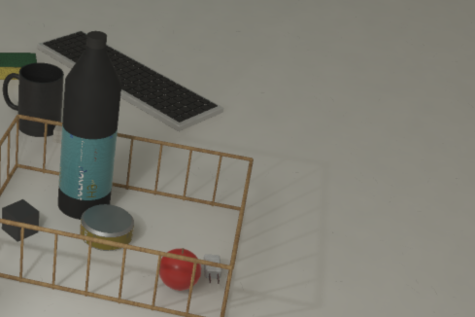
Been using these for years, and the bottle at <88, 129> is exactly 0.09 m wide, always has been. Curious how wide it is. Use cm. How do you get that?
Physical size = 9.0 cm, as given
Answer: 9.0 cm
